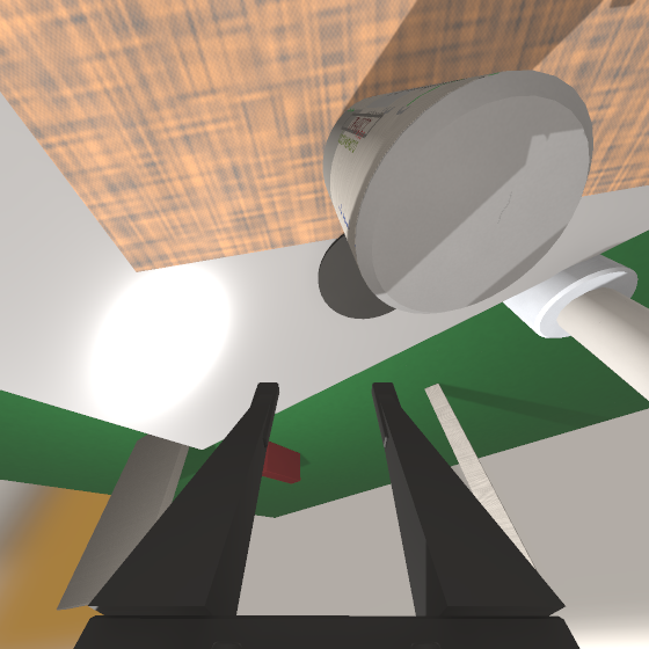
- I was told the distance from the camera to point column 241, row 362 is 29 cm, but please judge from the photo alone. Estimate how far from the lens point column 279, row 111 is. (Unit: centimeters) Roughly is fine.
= 14
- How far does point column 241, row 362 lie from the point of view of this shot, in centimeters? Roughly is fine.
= 28
